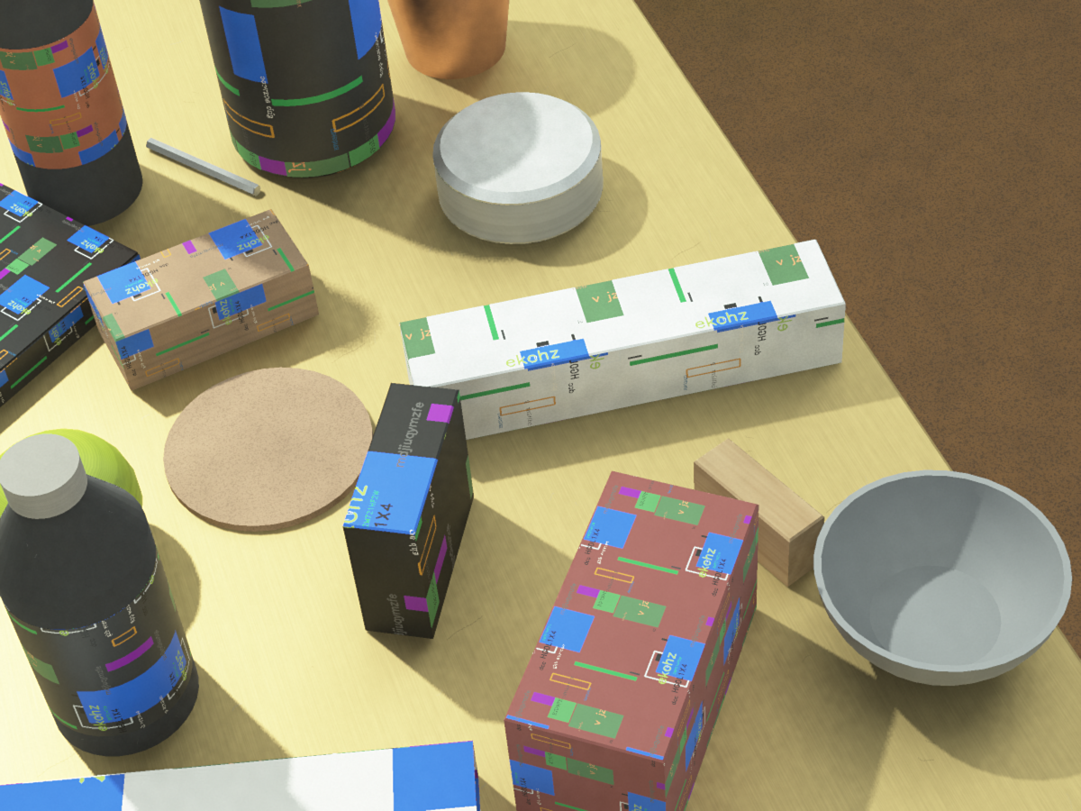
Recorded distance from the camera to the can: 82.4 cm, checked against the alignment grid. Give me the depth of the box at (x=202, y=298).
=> 78.4 cm
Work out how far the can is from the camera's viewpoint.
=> 82.4 cm
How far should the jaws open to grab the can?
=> 6.8 cm
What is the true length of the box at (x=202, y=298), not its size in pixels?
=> 8.4 cm
